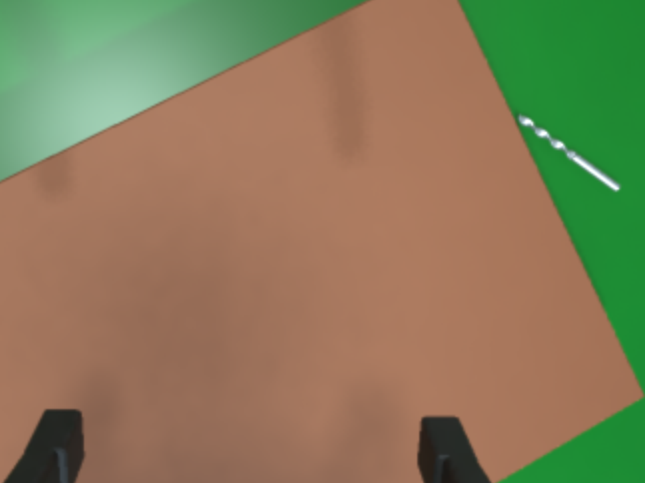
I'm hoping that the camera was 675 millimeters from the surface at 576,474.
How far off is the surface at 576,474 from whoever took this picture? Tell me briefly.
The camera sees the surface at 576,474 at a depth of 316 millimeters.
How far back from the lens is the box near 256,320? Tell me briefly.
The box near 256,320 sits 253 millimeters from the camera.
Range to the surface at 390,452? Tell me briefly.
The distance between the lens and the surface at 390,452 is 265 millimeters.
